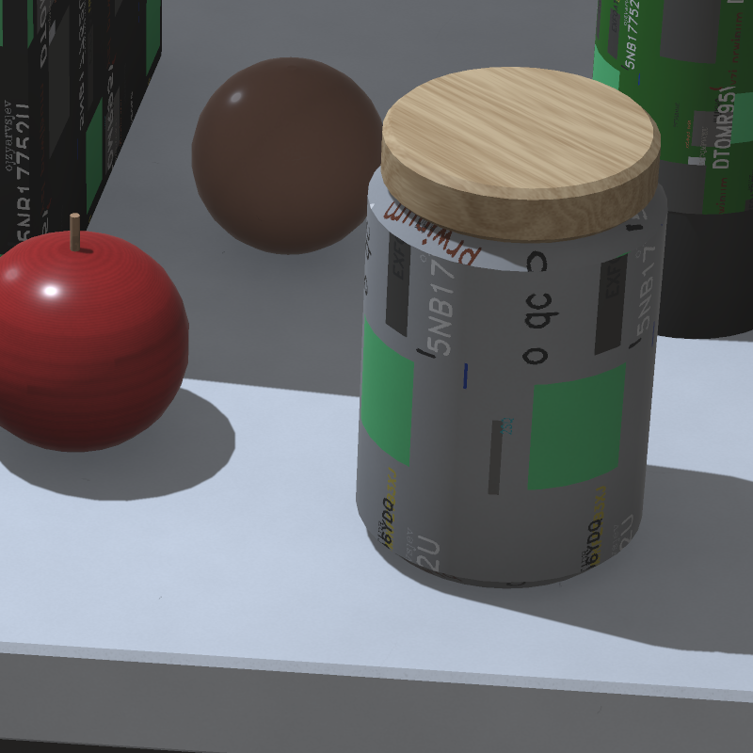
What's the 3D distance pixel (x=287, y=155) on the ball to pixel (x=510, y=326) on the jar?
~172 mm
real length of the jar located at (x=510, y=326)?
~131 mm
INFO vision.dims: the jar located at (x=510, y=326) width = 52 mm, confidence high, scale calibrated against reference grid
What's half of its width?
26 mm
